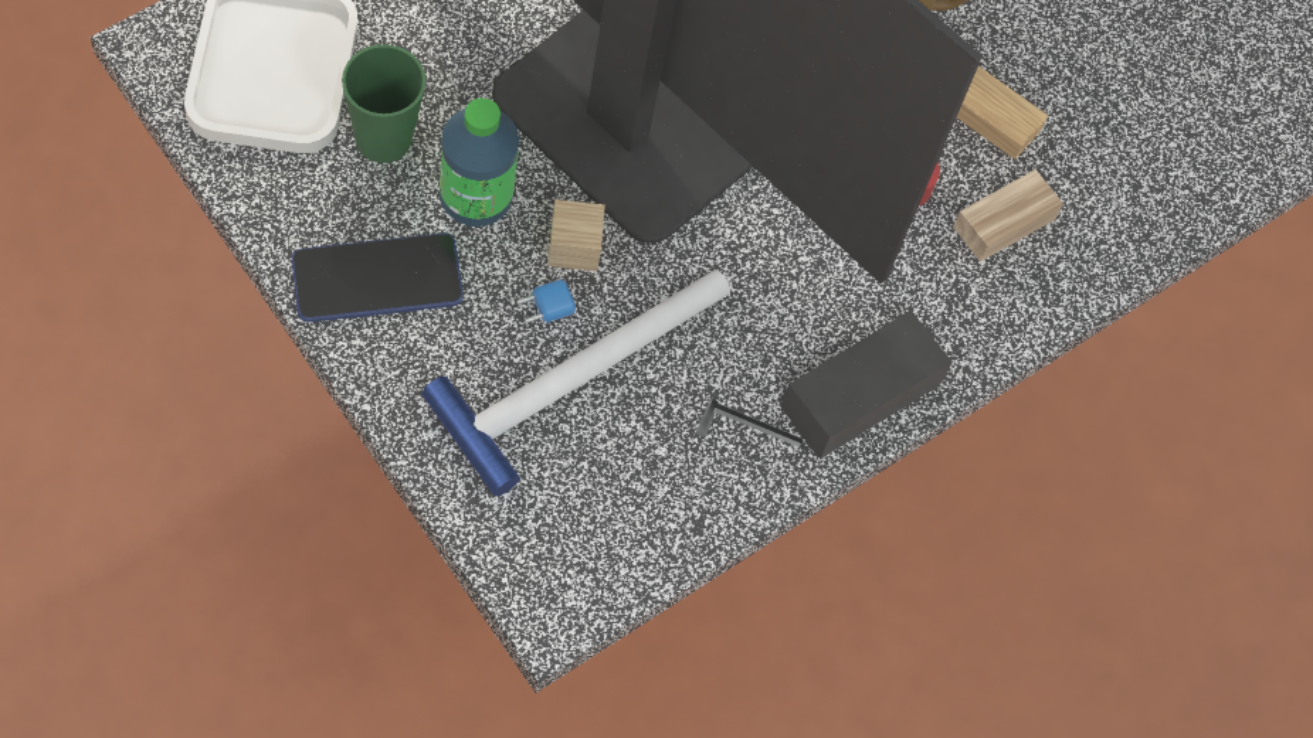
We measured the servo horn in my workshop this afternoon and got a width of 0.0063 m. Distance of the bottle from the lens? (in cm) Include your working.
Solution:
True span ~ 6.4 cm
Edge pixels: (442, 160), (517, 164)
Apparent span = sqrt((517 - 442)**2 + (164 - 160)**2) = 75 px
Focal length ~ 2440 px
Depth = focal length * true span / apparent span = 2440 * 6.4 / 75 = 208.2 cm
